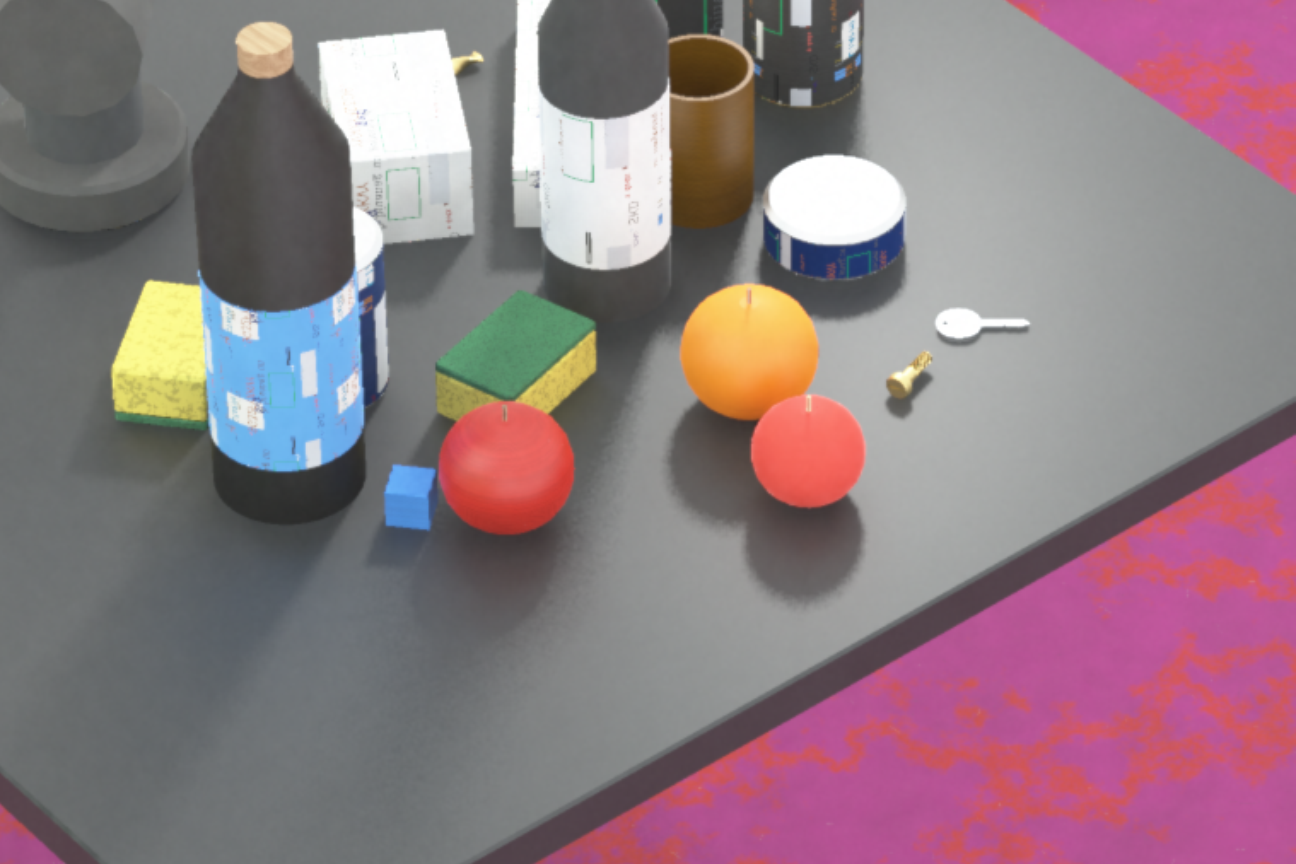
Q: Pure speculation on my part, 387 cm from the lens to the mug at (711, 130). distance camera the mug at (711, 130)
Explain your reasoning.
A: True size ~ 11.4 cm
Edge pixels: (710, 36), (713, 225)
Apparent size = sqrt((713 - 710)**2 + (225 - 36)**2) = 189 px
Focal length ~ 6530 px
Depth = focal length * true size / apparent size = 6530 * 11.4 / 189 = 393.9 cm
